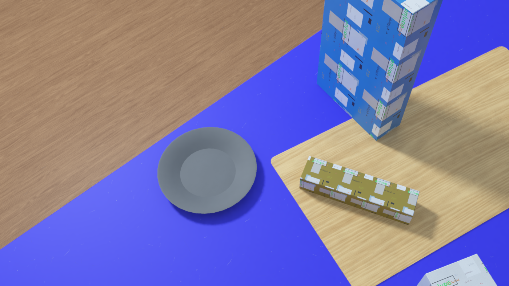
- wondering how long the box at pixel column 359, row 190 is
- 0.193 metres
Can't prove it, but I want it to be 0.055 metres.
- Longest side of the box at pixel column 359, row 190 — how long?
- 0.193 metres
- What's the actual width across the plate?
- 0.176 metres
